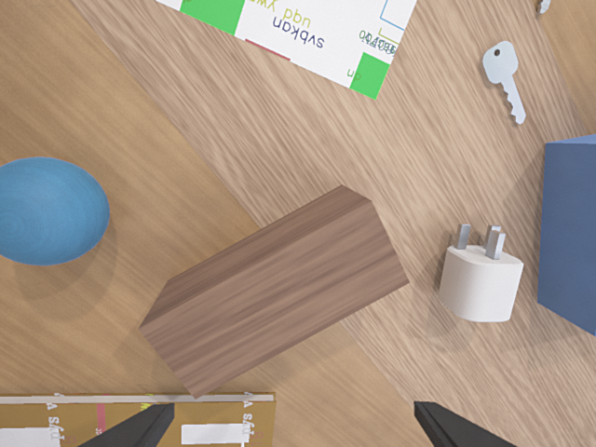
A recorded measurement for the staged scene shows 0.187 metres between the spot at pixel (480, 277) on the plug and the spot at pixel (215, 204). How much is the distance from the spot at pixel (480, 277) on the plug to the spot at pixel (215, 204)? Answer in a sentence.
The vector from the spot at pixel (480, 277) on the plug to the spot at pixel (215, 204) has a length of 0.187 metres.
